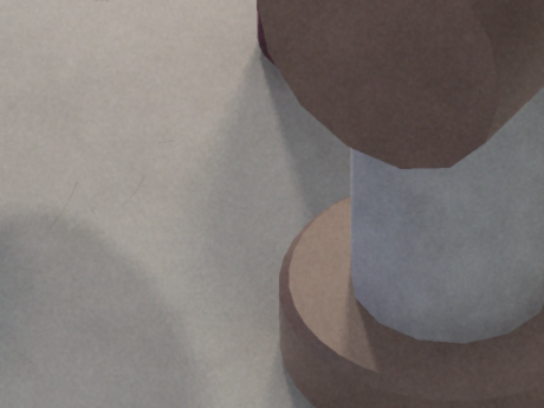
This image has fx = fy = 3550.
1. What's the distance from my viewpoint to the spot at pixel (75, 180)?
~148 centimetres
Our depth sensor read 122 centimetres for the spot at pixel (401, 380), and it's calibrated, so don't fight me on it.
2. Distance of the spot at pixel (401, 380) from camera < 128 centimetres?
Yep
